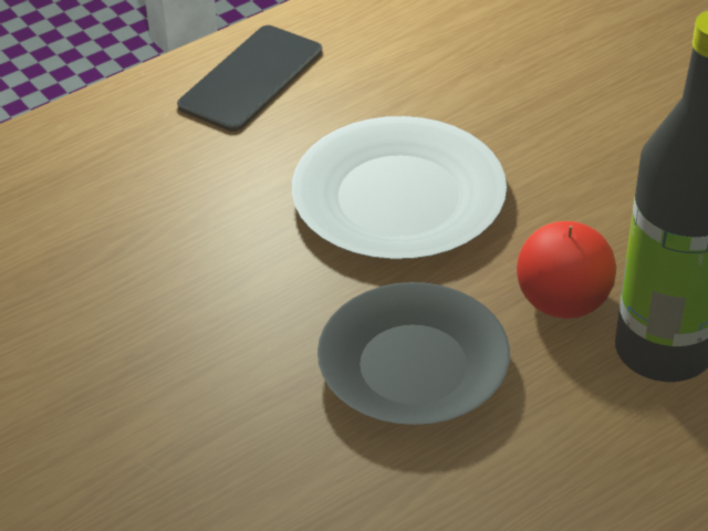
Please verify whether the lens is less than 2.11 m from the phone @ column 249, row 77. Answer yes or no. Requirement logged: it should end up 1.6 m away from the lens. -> Yes
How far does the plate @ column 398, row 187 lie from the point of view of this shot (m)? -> 1.329
